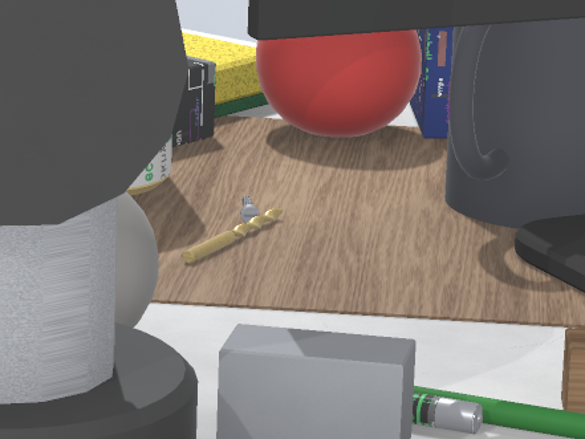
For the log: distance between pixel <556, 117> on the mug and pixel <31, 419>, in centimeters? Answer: 38.9 cm
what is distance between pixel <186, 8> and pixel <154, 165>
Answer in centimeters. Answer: 60.1 cm
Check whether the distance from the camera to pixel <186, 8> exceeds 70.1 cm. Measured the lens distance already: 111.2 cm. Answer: Yes
